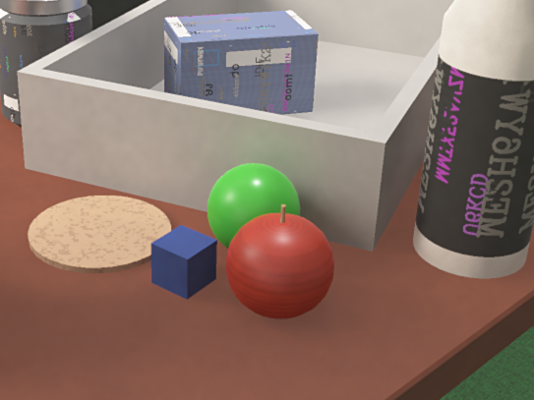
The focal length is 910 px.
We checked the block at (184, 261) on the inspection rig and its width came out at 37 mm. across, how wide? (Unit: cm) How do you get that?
True size ≈ 3.7 cm (from the question)
So the width is 3.7 cm.
